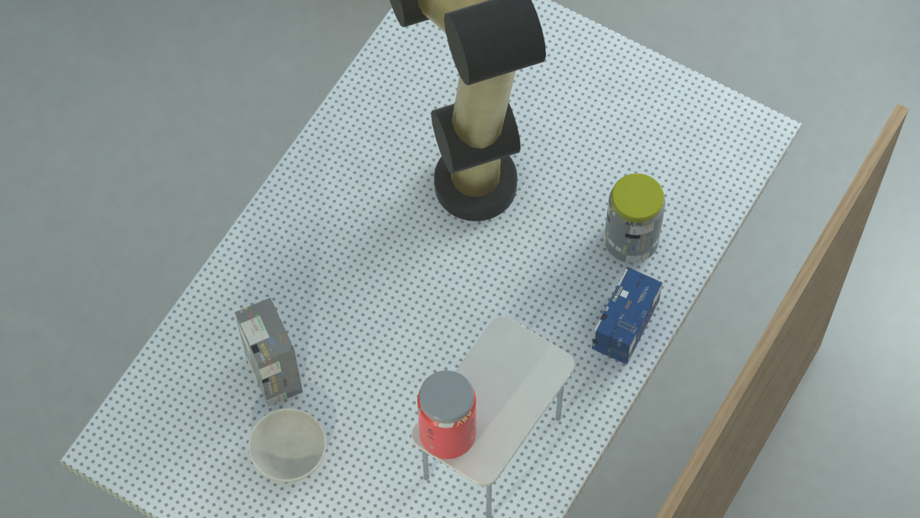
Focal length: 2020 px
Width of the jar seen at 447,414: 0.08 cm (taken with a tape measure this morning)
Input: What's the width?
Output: Roughly 0.08m. The 0.08 cm figure must have the wrong number or unit.
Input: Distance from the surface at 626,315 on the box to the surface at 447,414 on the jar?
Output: 0.48m
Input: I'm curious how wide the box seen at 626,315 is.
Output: 0.07m
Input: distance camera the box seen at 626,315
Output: 3.15m
